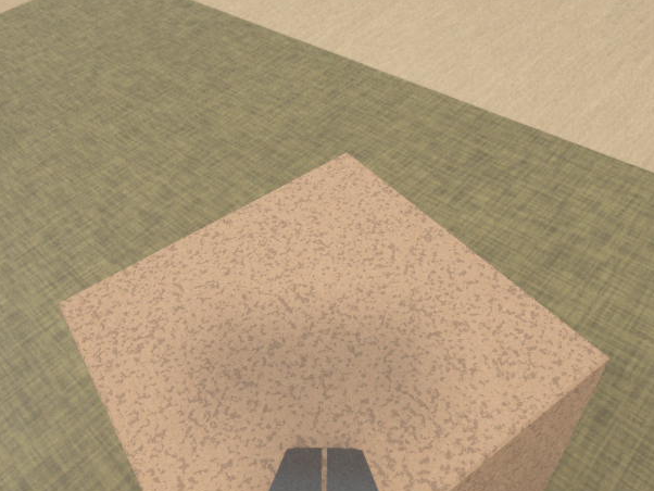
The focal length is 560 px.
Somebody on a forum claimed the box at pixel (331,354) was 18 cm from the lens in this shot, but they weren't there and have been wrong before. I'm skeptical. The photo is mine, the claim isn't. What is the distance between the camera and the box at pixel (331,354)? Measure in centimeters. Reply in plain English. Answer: The z-distance from the camera to the box at pixel (331,354) is 15.5 cm.
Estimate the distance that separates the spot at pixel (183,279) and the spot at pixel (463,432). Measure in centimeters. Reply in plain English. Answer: As the crow flies, the spot at pixel (183,279) to the spot at pixel (463,432) is 9.6 cm.
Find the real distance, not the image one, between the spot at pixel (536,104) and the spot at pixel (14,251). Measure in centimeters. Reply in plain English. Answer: The straight-line distance between the spot at pixel (536,104) and the spot at pixel (14,251) is 186.1 cm.
